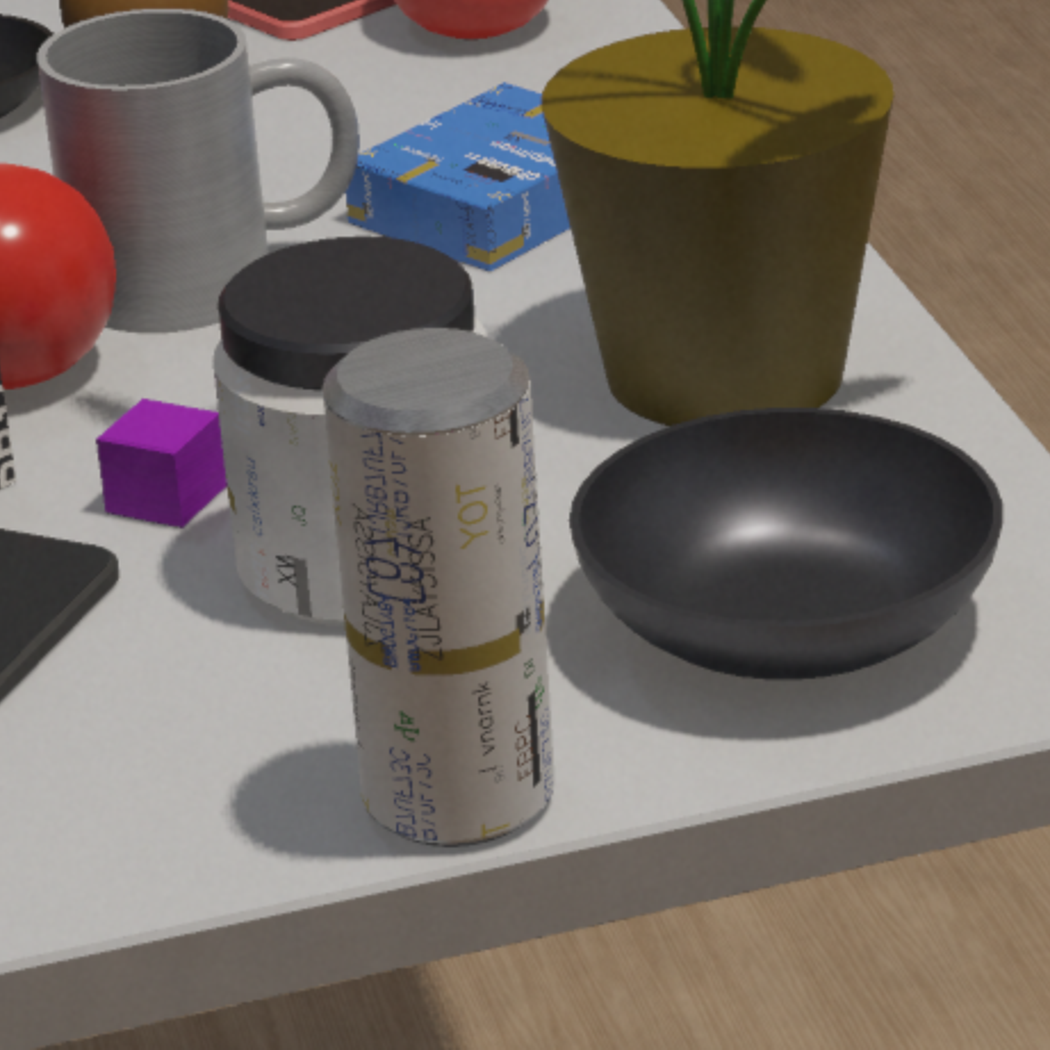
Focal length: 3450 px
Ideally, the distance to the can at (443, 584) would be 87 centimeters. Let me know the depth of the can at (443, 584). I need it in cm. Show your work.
True size ~ 14.0 cm
Edges: (422, 328), (459, 846)
Size in pixels = sqrt((459 - 422)**2 + (846 - 328)**2) = 519 px
Depth = focal length * true size / size in pixels = 3450 * 14.0 / 519 = 93.1 cm
